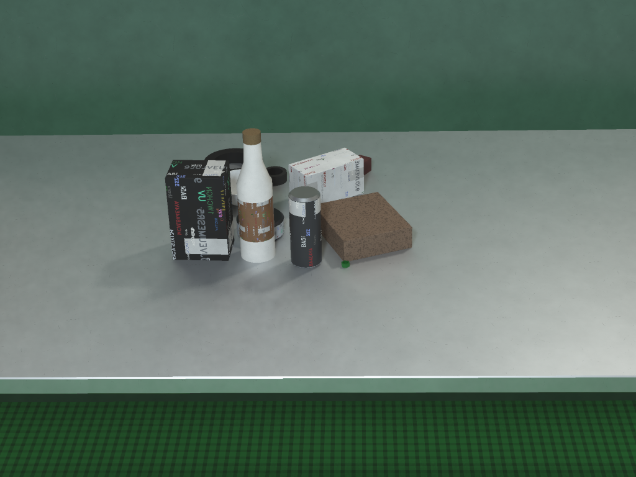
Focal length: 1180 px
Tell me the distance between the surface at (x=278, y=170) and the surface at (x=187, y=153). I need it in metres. 0.23 meters.
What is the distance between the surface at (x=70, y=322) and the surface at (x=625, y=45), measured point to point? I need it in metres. 1.37 meters.
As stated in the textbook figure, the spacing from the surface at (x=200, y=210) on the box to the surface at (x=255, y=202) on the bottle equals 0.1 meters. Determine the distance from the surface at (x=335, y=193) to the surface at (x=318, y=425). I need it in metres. 0.96 meters.
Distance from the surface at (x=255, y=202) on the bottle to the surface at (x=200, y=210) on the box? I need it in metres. 0.1 meters.
